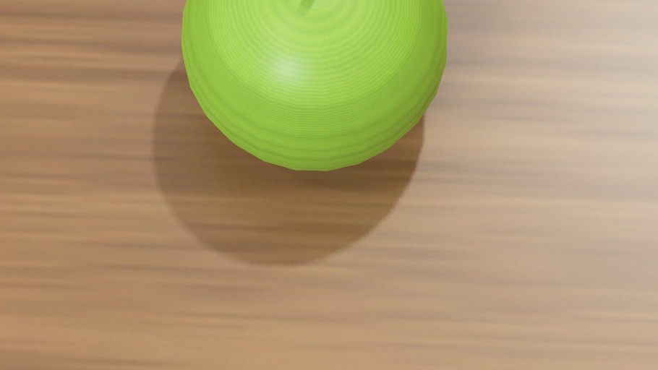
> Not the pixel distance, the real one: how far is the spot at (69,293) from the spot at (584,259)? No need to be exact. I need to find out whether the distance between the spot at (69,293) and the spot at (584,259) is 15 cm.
Close to 12 cm.
